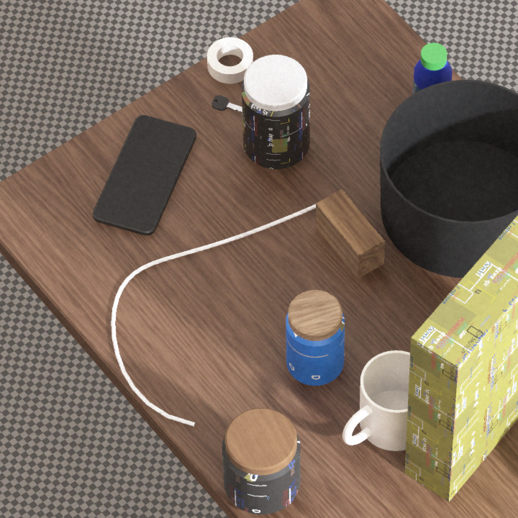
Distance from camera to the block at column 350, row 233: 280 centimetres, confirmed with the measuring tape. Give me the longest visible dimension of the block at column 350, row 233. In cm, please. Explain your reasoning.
Depth ≈ 280.0 cm, as given
Endpoints: (322, 200), (377, 267)
Apparent span = √((377 - 322)² + (267 - 200)²) = 87 px
Focal length ≈ 3230 px
Actual span = depth · apparent span / focal length = 280.0 · 87 / 3230 = 7.5 cm
